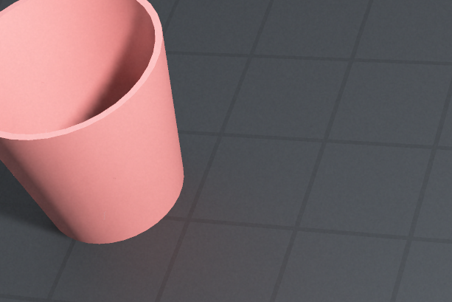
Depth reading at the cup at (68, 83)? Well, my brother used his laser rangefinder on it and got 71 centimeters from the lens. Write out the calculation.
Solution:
Distance: about 71.0 cm (from the question)
Answer: 71.0 cm
